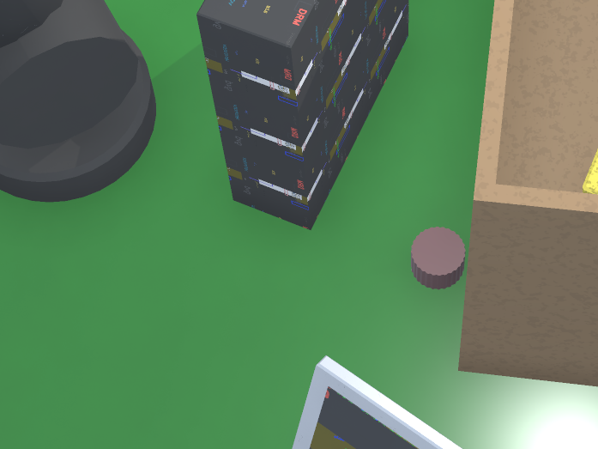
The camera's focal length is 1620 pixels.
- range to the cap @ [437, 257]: 38 inches
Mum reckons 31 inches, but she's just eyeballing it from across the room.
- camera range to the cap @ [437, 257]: 38 inches
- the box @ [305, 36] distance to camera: 33 inches
